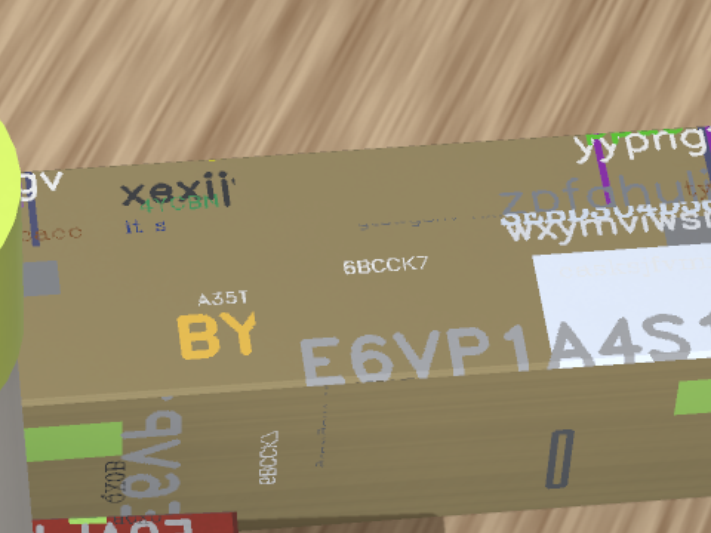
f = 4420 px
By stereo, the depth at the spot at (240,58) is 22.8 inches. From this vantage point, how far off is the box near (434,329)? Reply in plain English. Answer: It's 20.2 inches away.
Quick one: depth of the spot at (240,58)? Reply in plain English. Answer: That's 22.8 inches.
